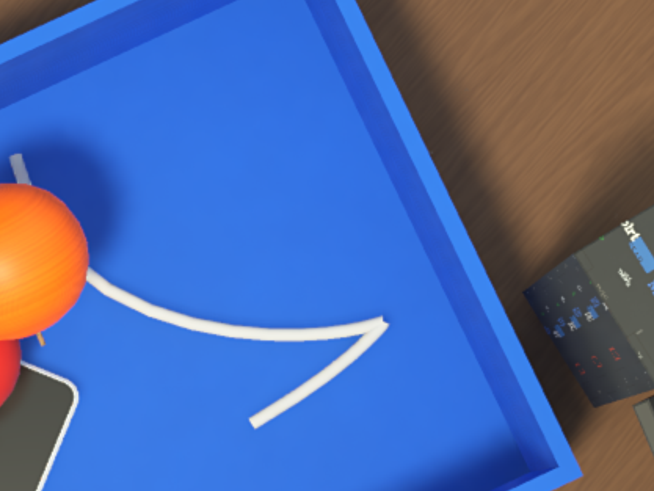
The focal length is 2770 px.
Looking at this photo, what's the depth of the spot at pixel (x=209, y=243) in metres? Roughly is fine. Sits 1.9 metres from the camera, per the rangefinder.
1.9 metres
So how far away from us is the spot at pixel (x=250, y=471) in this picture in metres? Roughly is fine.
1.9 metres
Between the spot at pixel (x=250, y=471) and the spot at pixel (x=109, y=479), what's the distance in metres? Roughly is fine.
0.1 metres
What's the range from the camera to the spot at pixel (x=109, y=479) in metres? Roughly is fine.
1.9 metres
